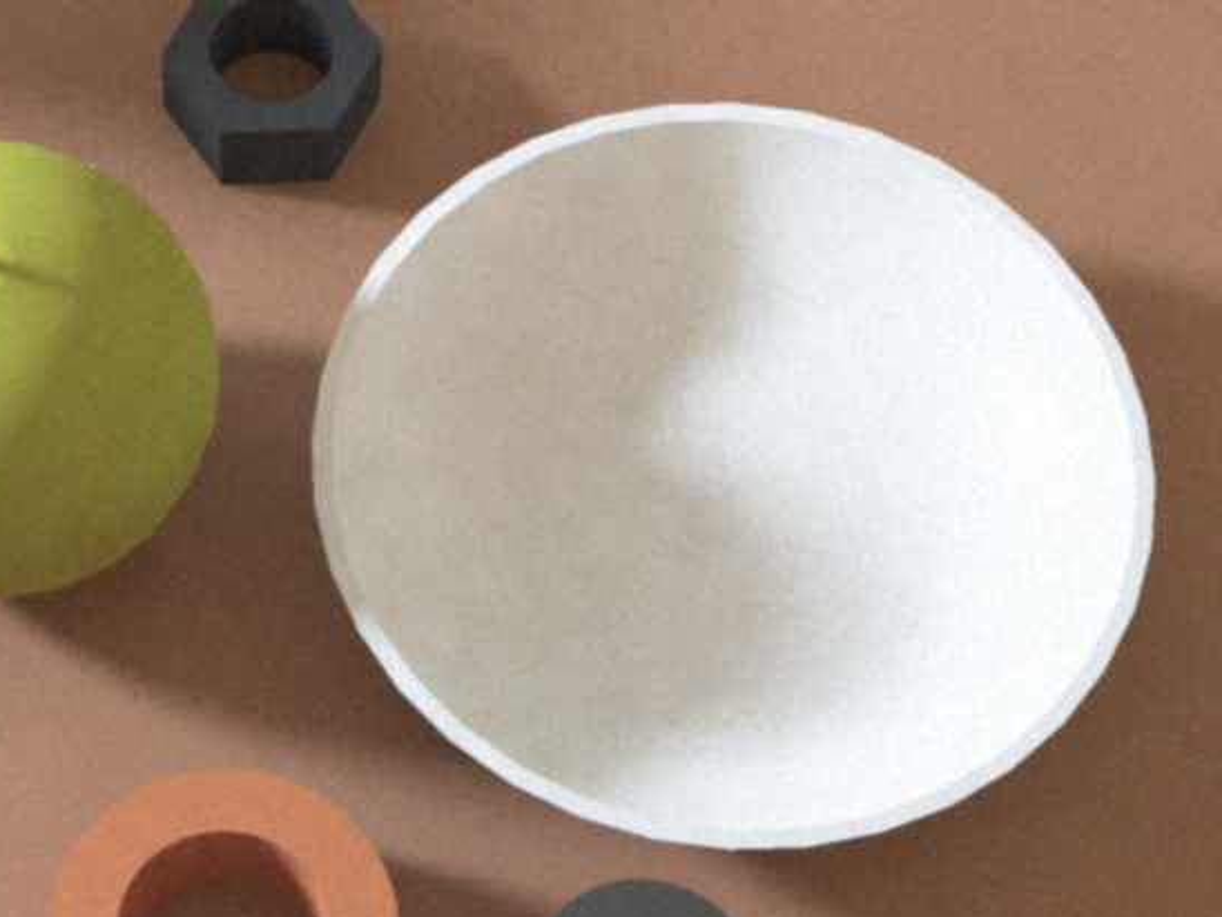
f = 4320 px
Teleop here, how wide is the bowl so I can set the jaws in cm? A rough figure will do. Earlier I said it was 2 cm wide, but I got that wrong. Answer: 13
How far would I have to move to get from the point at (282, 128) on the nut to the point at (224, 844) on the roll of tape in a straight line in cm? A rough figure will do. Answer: 13
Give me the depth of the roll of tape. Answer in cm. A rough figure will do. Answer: 66
